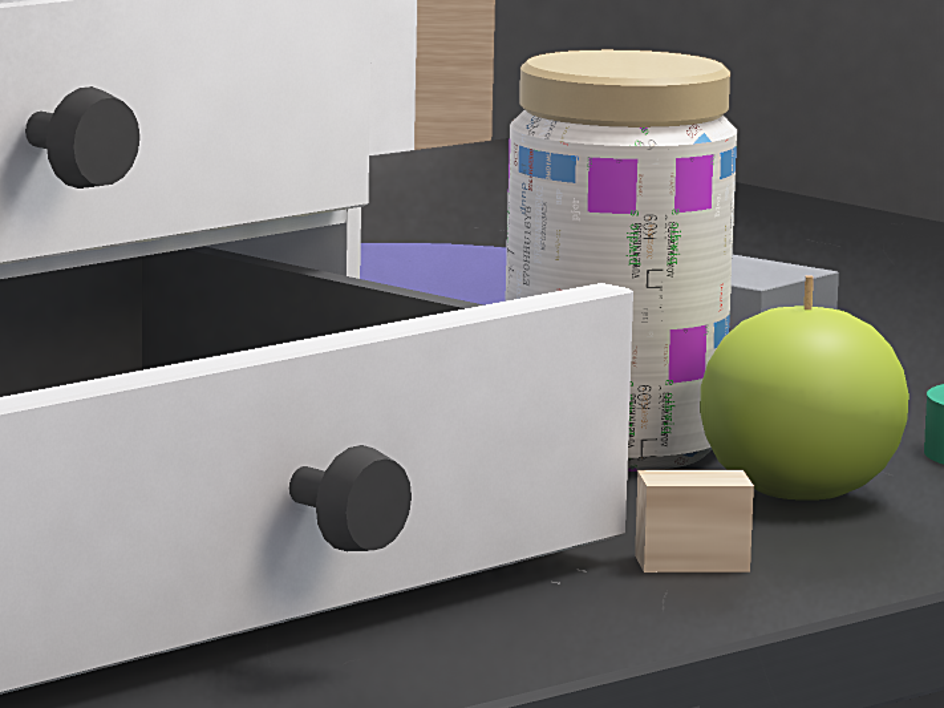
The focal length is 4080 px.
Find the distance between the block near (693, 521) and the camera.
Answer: 115 cm
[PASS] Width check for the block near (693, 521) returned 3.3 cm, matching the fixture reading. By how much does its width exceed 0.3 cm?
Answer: 3 cm
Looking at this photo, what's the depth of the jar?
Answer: 125.8 cm
